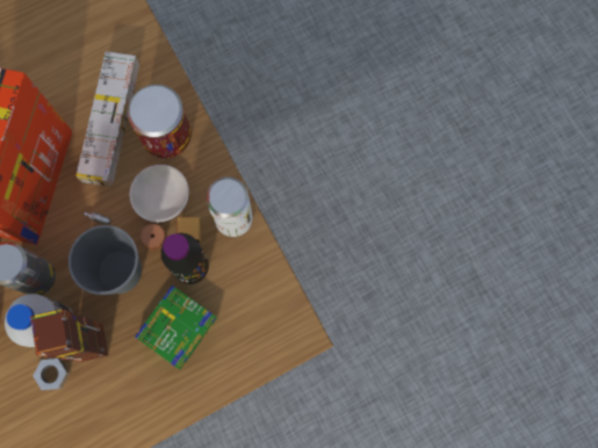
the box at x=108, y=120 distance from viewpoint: 1115 mm
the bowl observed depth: 1117 mm
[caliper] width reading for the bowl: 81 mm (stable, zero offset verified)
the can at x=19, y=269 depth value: 961 mm
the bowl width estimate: 81 mm
